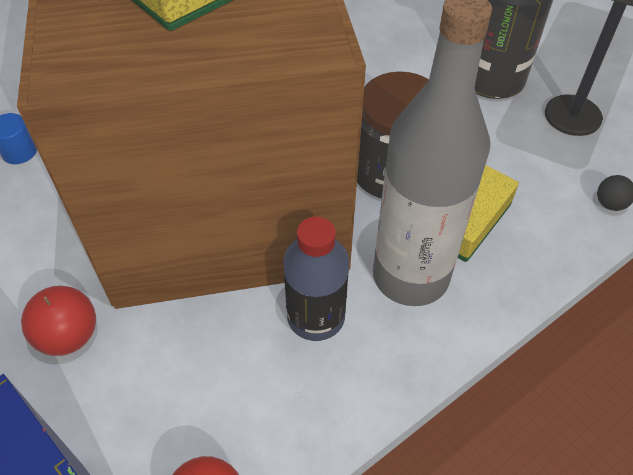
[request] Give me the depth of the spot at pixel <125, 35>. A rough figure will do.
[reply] Roughly 19 inches.
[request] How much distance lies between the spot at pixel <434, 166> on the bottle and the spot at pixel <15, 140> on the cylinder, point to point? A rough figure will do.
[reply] They're about 19 inches apart.
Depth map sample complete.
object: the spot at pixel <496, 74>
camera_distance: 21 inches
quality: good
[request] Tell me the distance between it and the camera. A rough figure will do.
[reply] That's 21 inches.
